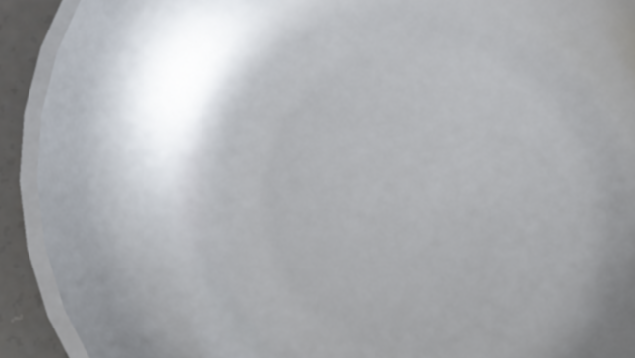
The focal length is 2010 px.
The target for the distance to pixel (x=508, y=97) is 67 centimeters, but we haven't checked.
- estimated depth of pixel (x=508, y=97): 38 centimeters.
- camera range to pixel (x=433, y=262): 37 centimeters.
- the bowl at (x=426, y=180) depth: 37 centimeters.
